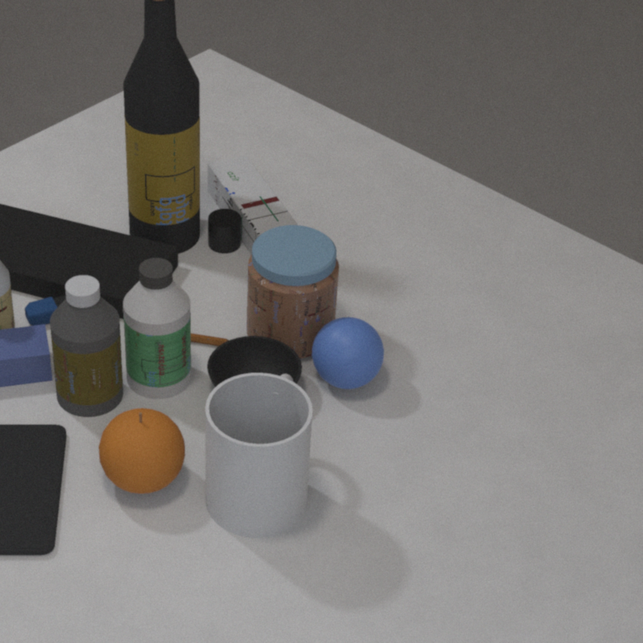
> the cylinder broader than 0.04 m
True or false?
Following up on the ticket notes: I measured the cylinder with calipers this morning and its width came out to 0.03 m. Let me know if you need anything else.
False
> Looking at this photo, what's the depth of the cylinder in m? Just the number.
1.3
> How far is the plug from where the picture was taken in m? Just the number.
1.23
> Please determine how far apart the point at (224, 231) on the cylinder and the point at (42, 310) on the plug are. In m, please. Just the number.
0.19
